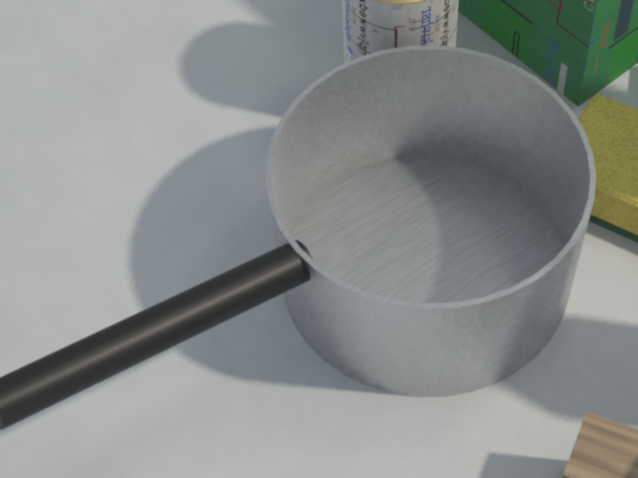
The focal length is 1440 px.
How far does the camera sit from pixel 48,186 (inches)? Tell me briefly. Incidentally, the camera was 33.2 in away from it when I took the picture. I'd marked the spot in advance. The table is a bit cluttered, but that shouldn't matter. The camera is 33.2 in from pixel 48,186.
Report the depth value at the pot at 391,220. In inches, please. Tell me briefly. Depth: 32.1 in.
